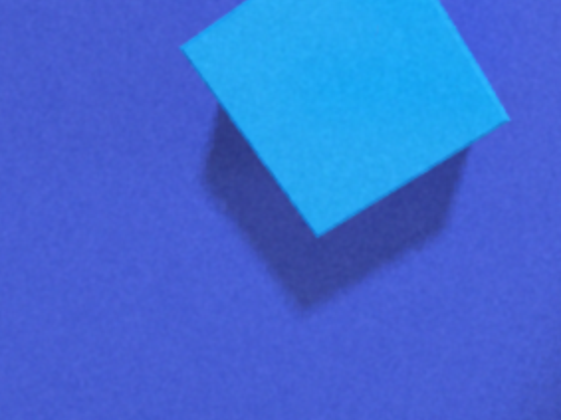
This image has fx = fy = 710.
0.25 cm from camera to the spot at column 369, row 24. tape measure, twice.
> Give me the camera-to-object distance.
About 14.3 cm, going by the photo. Is 0.25 cm a typo?
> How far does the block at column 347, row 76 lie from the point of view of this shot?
14.7 cm.
